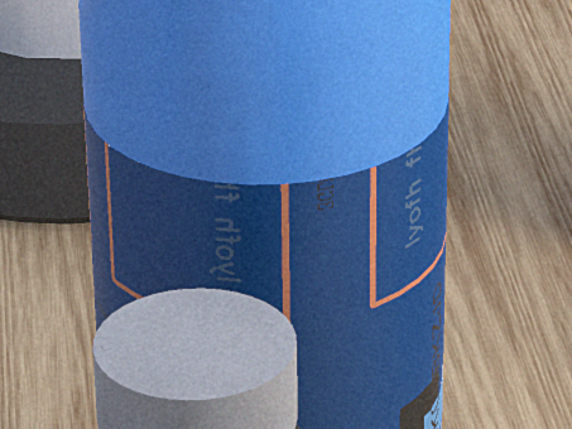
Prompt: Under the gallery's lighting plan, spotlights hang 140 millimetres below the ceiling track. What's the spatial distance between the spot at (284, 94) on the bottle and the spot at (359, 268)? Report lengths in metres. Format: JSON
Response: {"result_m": 0.038}

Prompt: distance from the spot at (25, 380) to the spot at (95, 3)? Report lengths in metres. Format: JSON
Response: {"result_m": 0.174}

